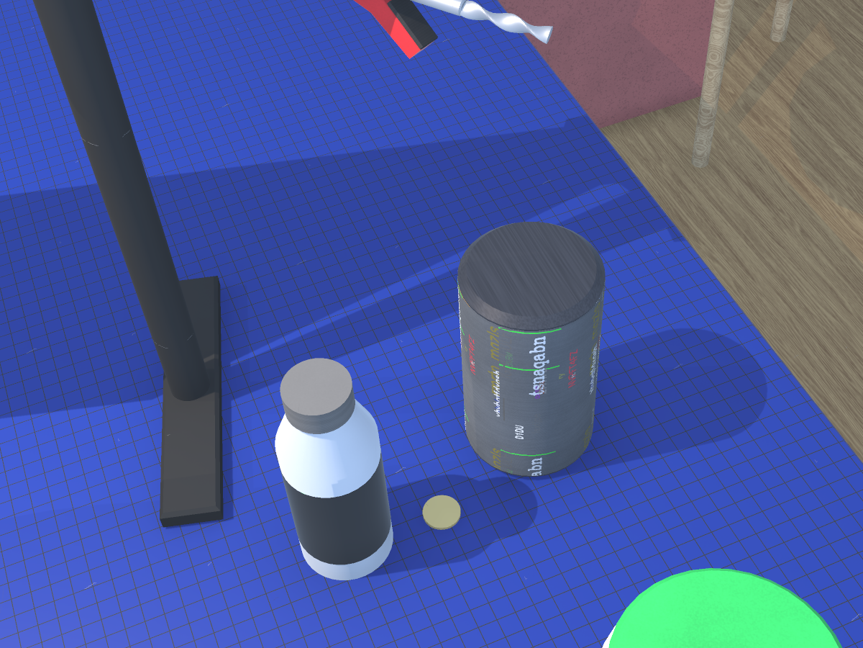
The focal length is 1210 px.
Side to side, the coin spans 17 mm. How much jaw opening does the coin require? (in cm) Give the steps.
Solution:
Real size: about 1.7 cm (from the question)
Answer: 1.7 cm
